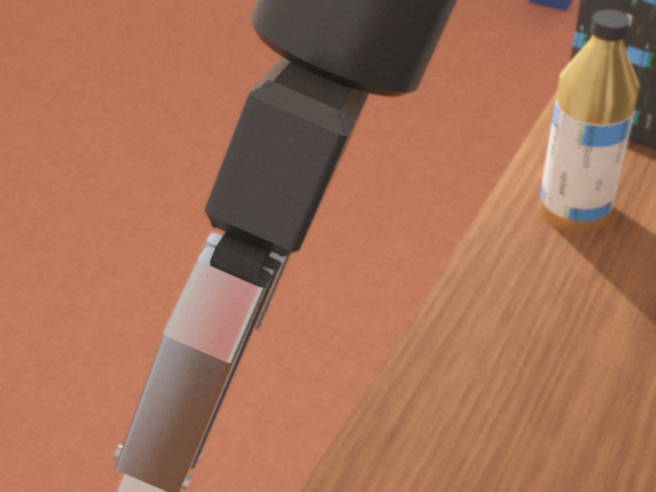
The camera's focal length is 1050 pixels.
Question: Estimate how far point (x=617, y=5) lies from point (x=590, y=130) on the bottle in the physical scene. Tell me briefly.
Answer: Roughly 6.9 inches.

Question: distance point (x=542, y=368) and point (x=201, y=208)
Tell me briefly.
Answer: 61.2 inches or so.

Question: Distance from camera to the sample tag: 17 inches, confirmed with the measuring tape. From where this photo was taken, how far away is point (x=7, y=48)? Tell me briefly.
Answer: I'd say 112.6 inches.

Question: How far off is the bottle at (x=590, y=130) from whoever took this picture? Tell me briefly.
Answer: About 35.9 inches from the camera.

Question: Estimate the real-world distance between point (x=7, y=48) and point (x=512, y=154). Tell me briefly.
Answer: Straight line: 55 inches.

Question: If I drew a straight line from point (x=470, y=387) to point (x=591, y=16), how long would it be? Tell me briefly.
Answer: It comes to 16.4 inches.

